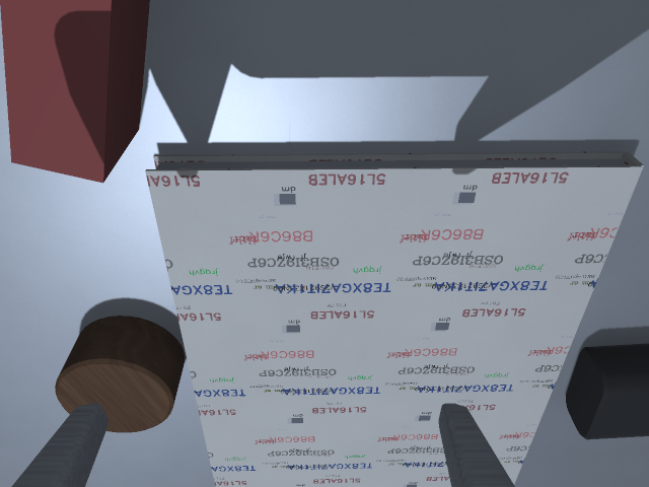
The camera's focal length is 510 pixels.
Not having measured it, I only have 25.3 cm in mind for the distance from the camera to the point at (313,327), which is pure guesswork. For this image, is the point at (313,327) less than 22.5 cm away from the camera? yes
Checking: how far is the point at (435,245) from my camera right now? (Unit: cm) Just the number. 16.8
